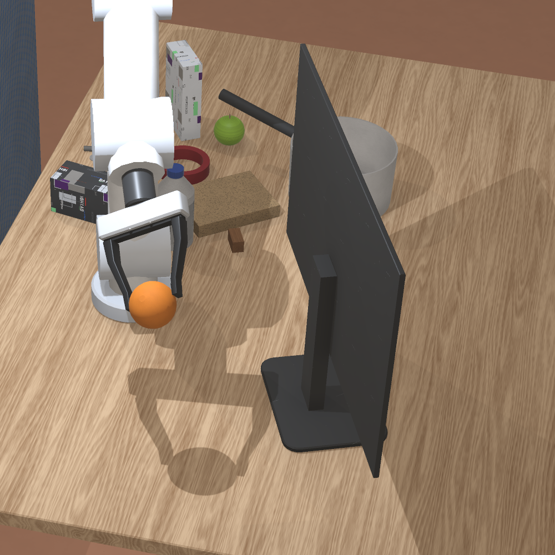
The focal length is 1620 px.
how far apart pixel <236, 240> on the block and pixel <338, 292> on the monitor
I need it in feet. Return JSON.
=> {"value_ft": 1.7}
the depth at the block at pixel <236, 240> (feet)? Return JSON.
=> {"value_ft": 9.6}
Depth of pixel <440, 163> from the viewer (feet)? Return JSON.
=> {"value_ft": 10.5}
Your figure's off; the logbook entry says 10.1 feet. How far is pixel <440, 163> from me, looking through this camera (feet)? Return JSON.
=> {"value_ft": 10.1}
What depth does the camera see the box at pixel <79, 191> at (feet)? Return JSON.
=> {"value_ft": 9.3}
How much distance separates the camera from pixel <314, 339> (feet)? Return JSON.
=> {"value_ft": 7.9}
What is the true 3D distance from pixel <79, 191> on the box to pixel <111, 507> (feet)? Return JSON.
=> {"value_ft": 2.3}
